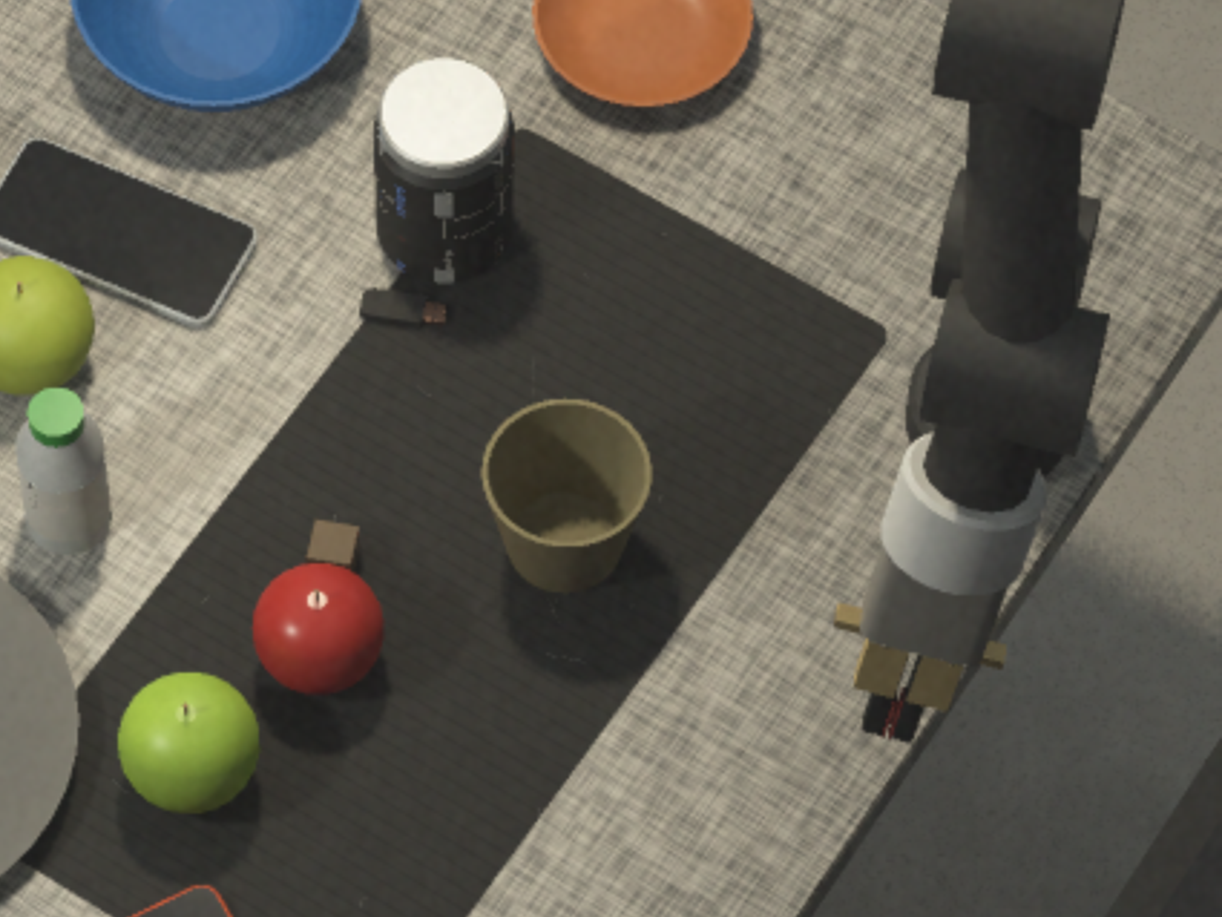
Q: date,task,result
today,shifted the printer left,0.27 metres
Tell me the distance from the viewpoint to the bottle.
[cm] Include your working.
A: Real size ≈ 4.5 cm
Edges: (22, 476), (105, 466)
Size in pixels = sqrt((105 - 22)^2 + (476 - 466)^2) = 84 px
Focal length ≈ 5750 px
Depth = focal length * real size / size in pixels = 5750 * 4.5 / 84 = 308.0 cm
